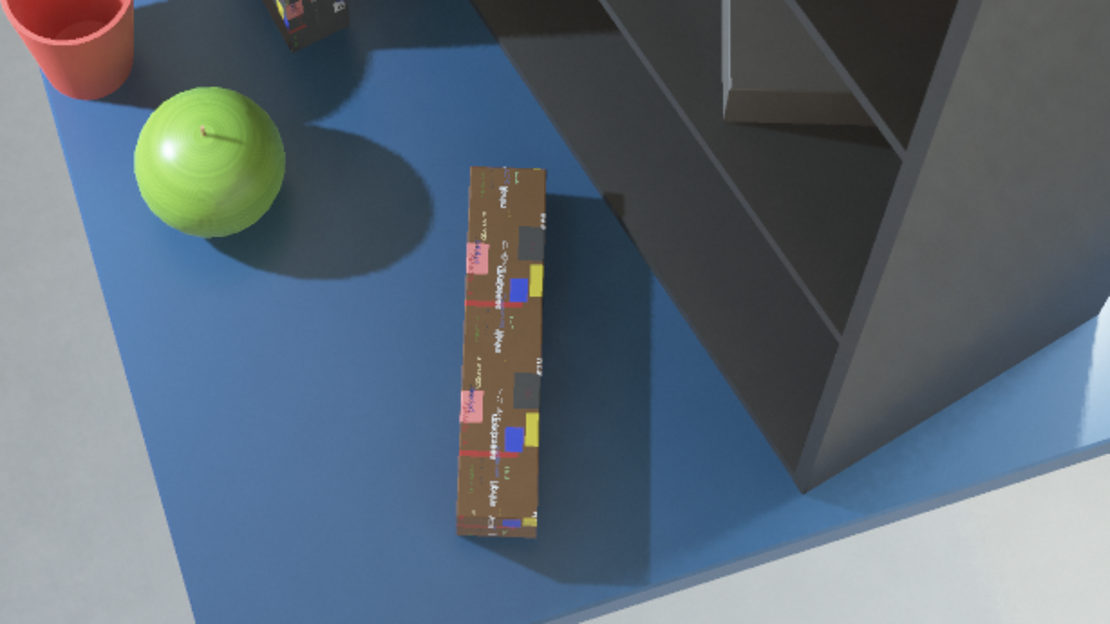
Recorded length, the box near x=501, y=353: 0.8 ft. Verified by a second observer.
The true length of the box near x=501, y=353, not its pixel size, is 0.8 ft.
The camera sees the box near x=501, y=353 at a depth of 6 ft.
